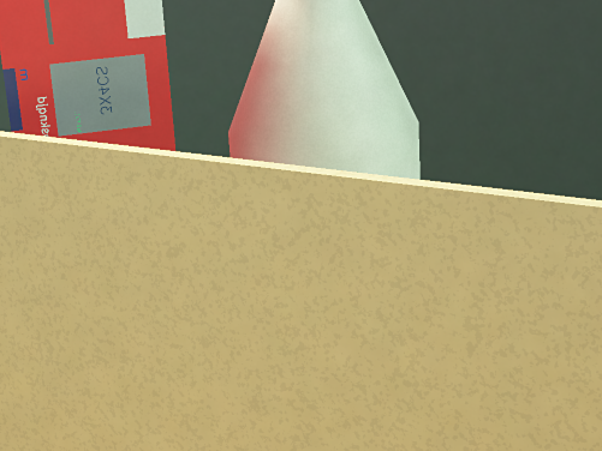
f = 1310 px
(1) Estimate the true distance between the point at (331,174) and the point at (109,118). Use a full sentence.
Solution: From the point at (331,174) to the point at (109,118) it is 0.12 meters.
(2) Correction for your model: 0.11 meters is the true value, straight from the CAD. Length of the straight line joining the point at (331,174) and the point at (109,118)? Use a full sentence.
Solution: Between the point at (331,174) and the point at (109,118), the distance is 0.11 meters.
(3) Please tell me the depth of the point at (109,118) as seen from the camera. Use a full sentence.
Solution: The camera is separated from the point at (109,118) by 0.402 meters.
